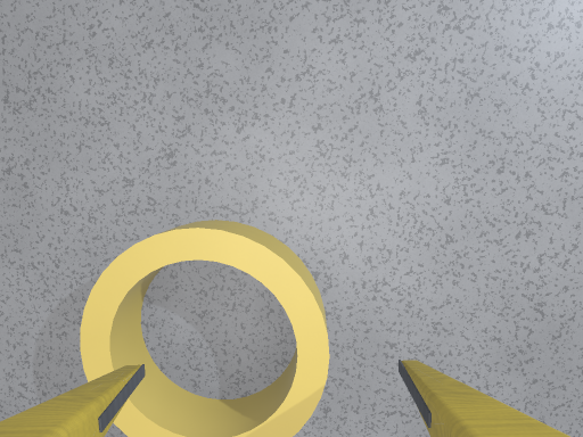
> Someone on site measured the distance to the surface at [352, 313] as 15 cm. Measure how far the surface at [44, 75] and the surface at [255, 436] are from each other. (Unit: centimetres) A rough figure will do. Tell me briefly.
18 cm
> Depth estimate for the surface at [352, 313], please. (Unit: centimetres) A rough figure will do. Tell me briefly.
Depth: 15 cm.
